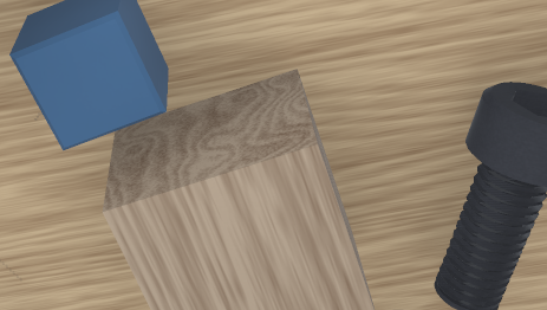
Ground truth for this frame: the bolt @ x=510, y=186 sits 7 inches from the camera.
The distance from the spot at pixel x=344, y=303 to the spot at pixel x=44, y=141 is 3 inches.
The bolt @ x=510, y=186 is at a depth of 7 inches.
